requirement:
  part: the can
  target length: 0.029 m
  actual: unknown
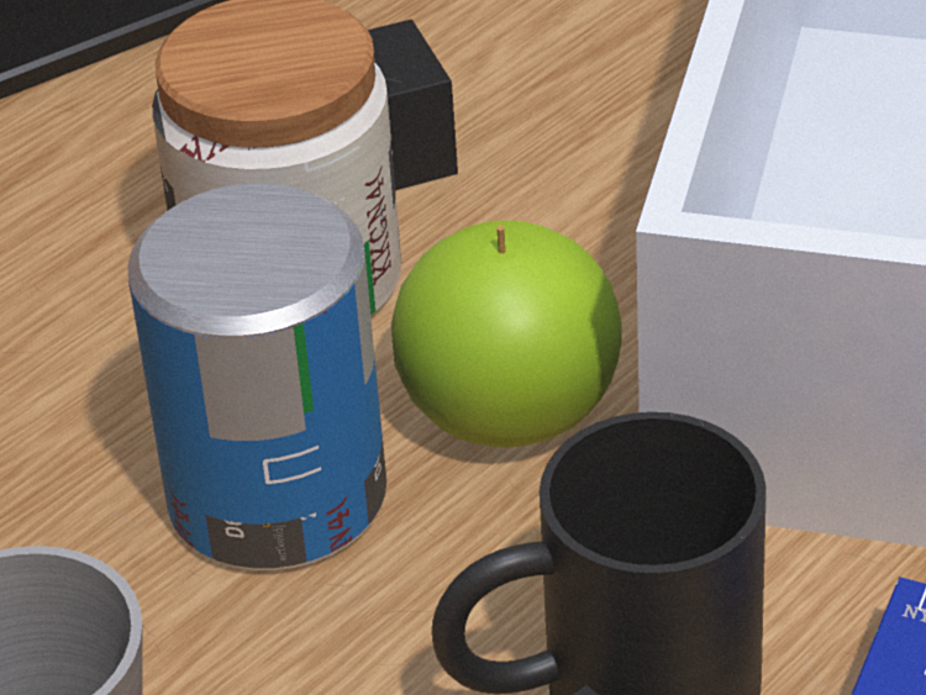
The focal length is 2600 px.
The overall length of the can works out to 0.126 m.
